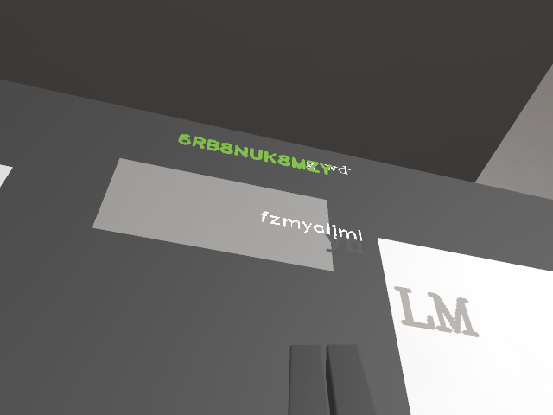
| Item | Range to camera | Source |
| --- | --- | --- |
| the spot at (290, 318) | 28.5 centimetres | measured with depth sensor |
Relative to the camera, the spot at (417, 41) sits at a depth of 61.4 centimetres.
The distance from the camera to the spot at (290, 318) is 28.5 centimetres.
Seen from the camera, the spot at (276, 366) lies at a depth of 26.1 centimetres.
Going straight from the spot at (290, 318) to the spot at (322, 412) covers 18 centimetres.
